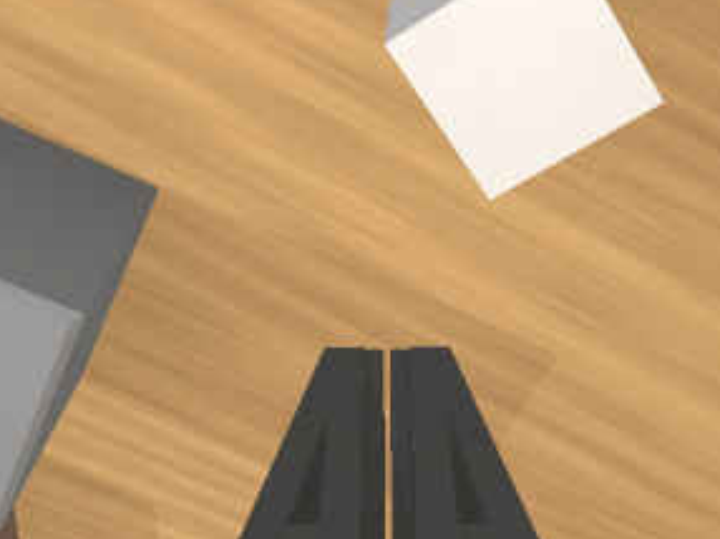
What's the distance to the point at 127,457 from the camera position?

7.9 inches

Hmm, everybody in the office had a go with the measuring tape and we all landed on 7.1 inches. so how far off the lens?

7.1 inches

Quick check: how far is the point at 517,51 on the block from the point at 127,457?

4.2 inches

